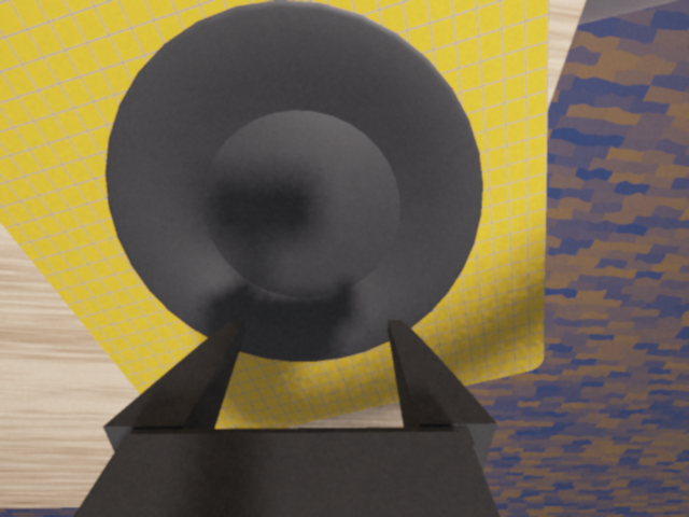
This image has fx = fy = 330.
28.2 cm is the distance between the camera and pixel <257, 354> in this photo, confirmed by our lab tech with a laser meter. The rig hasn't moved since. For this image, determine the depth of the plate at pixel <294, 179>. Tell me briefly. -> 23.6 cm from the camera.
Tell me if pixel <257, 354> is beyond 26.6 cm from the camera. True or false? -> True.
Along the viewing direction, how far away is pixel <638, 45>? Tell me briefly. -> It's 110.6 cm away.
